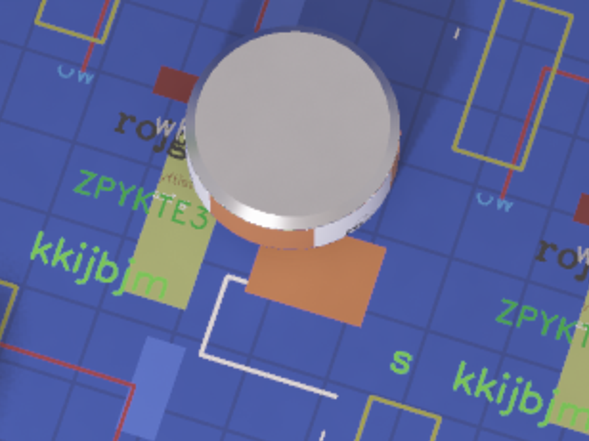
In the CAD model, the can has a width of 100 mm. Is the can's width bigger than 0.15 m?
no
